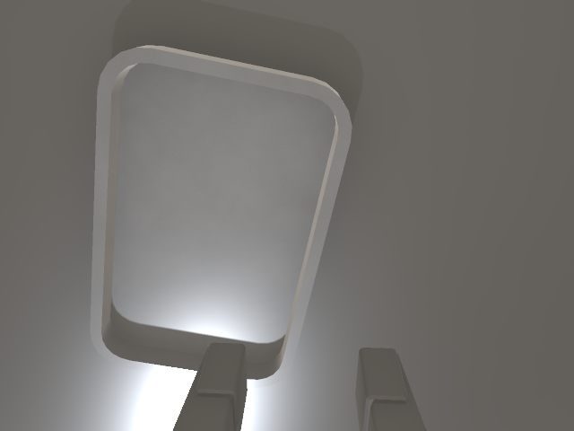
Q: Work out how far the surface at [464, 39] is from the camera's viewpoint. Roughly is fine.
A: 9 in.
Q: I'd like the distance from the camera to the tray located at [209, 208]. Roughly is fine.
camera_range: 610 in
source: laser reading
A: Roughly 11 in. The 610 in figure must have the wrong number or unit.
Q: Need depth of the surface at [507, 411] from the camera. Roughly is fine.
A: 14 in.
